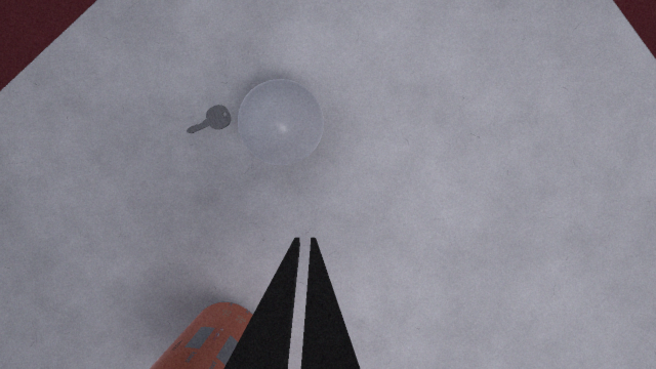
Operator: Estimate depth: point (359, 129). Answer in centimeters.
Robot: 32.1 cm
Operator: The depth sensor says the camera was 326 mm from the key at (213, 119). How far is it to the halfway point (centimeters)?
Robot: 16.3 cm
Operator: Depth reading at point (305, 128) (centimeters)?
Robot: 26.7 cm
